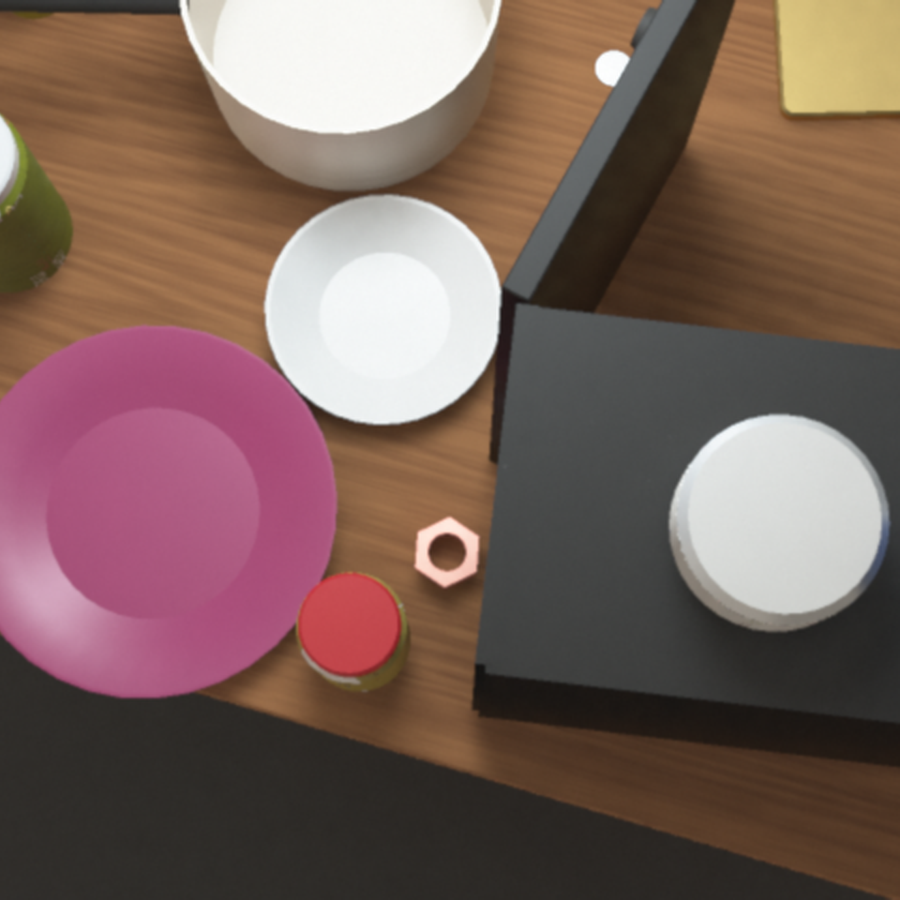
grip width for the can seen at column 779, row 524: 87 millimetres.
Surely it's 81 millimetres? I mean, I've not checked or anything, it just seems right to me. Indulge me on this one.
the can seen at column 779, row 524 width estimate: 87 millimetres.
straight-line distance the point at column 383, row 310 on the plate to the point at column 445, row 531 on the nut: 156 millimetres.
